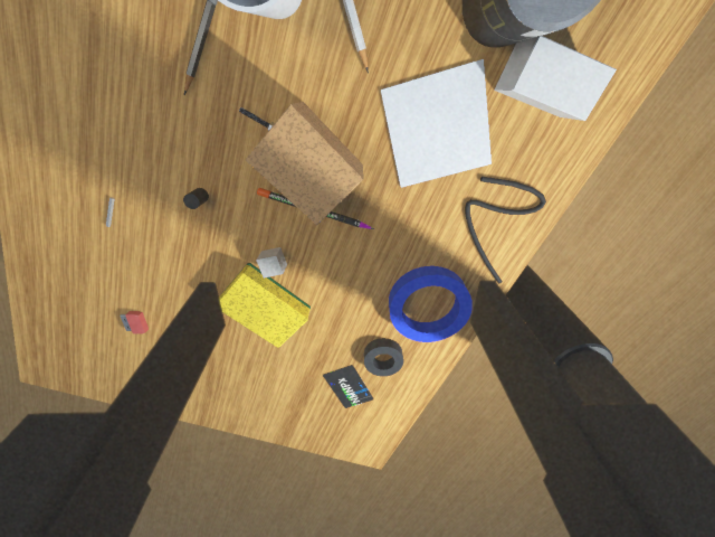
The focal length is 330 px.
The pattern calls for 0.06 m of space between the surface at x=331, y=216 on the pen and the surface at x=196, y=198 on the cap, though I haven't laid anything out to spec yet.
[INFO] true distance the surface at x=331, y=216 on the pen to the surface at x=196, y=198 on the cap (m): 0.151
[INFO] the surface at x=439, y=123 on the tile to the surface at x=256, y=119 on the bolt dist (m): 0.193
